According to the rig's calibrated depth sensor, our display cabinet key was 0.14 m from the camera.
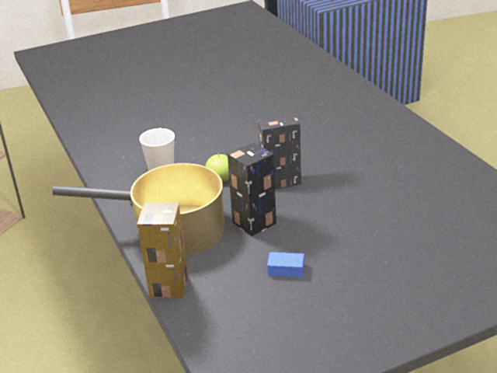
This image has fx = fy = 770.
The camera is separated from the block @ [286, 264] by 1.58 m.
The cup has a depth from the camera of 1.85 m.
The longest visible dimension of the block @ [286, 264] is 0.07 m.
